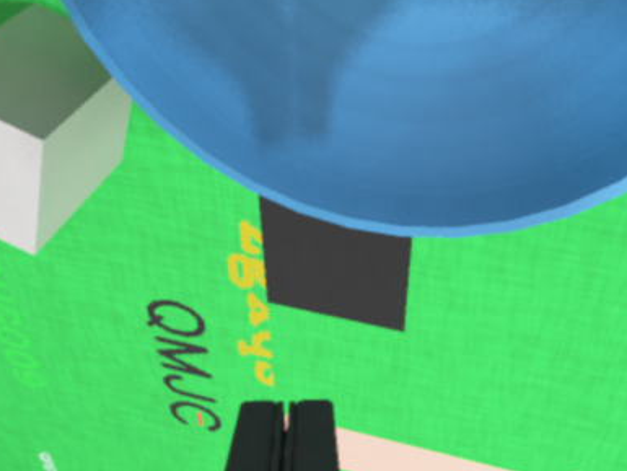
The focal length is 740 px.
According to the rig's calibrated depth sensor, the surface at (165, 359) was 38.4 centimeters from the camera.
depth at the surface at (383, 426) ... 36.2 centimeters.
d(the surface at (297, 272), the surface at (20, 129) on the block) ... 13 centimeters.
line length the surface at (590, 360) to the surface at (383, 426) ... 11.2 centimeters.
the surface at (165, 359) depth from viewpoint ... 38.4 centimeters.
